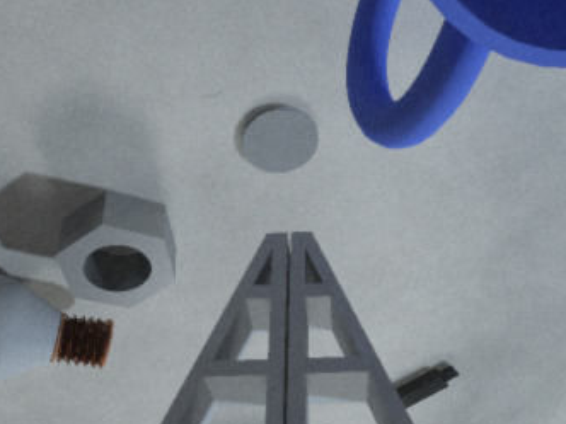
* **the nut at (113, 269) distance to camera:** 22 centimeters
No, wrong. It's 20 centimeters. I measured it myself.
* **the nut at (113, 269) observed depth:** 20 centimeters
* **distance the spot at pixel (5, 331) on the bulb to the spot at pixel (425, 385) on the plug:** 16 centimeters
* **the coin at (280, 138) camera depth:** 18 centimeters
